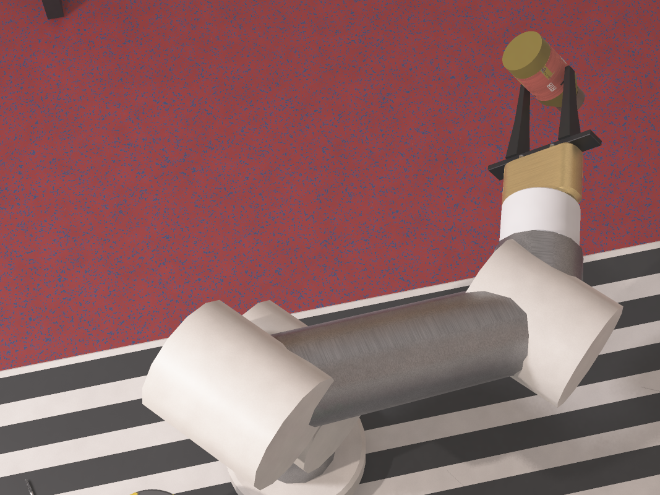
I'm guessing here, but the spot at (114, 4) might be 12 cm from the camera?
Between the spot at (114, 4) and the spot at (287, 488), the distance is 162 cm.
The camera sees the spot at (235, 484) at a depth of 125 cm.
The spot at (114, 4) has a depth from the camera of 265 cm.
